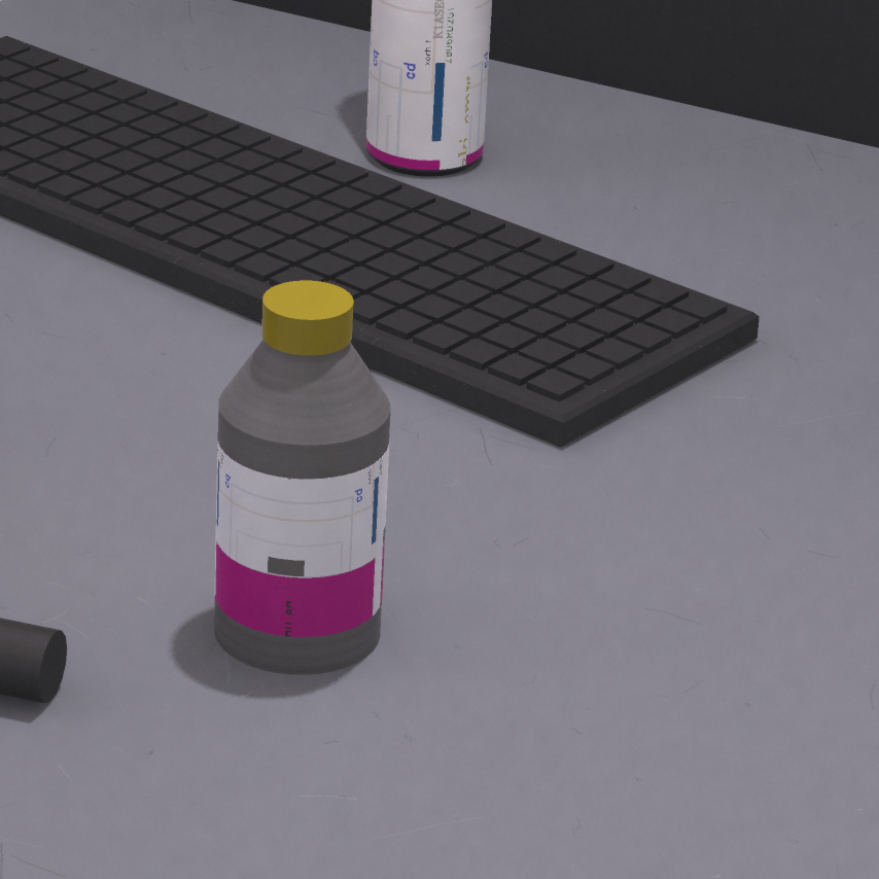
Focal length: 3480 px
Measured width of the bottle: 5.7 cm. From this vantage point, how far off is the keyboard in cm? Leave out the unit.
147.6
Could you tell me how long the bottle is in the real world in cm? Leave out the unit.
13.5
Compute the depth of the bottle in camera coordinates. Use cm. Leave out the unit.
115.1
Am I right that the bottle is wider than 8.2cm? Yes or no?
no
